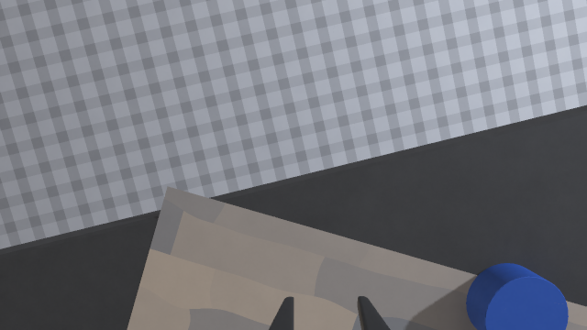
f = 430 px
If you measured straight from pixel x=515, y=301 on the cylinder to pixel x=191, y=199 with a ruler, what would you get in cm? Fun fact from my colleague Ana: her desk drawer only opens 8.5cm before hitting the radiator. 21.3
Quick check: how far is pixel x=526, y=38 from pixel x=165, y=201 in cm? 106.5
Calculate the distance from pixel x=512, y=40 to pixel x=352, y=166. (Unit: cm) 95.6
